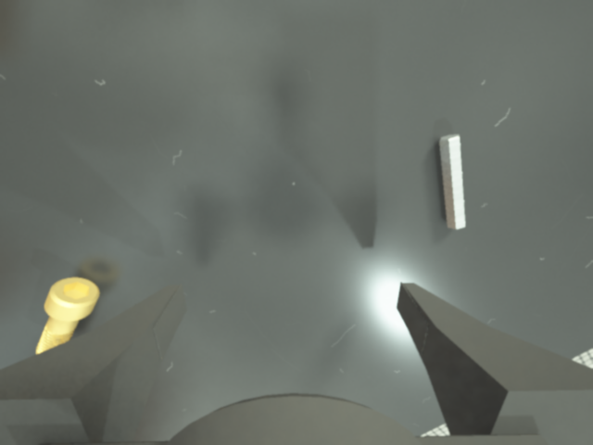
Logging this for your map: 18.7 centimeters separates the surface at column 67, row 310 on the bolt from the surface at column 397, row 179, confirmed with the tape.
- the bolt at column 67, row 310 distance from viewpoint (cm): 14.5
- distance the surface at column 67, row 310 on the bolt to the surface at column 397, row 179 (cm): 18.7
